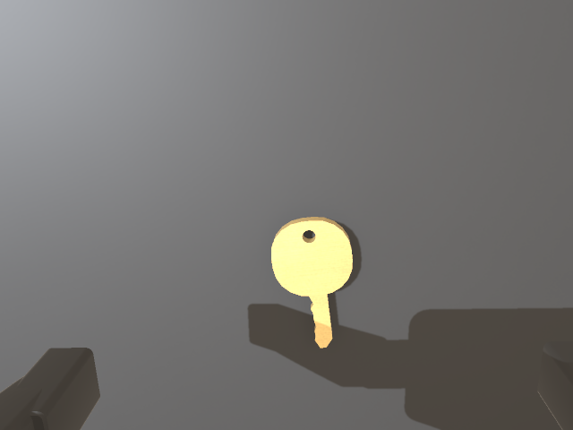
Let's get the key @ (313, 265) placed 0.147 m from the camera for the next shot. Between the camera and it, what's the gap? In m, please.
0.155 m
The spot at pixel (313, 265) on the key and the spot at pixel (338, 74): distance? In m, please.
0.056 m
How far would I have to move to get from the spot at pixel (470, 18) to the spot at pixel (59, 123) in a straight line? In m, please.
0.118 m
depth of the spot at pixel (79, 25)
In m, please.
0.143 m
